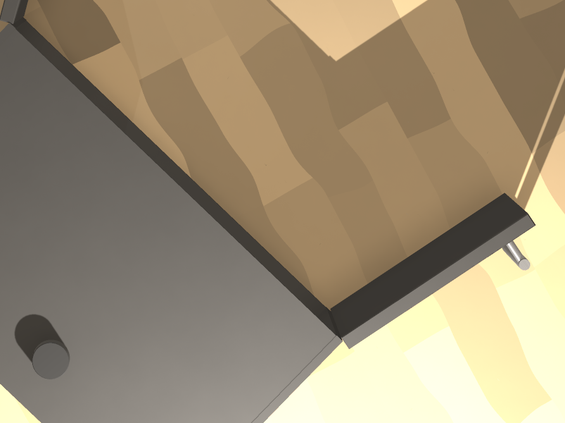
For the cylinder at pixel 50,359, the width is 0.03m.
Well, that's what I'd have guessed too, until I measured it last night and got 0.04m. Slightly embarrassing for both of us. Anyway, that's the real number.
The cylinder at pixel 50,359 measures 0.04m across.
